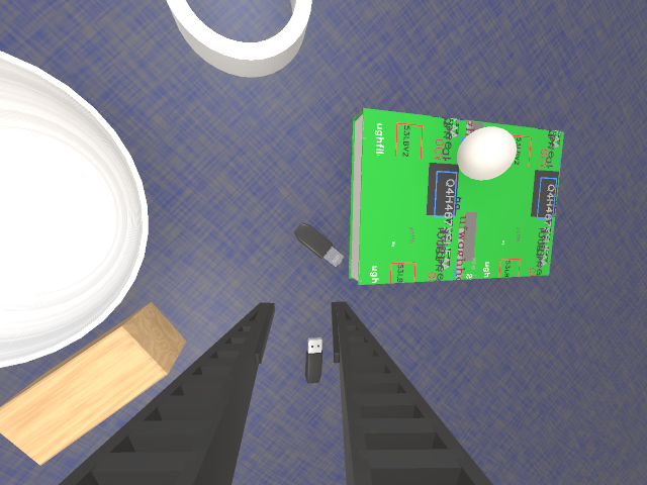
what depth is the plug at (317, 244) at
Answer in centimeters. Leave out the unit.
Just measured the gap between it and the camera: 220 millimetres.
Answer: 22
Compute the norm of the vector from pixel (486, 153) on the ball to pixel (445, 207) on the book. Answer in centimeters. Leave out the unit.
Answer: 5.2
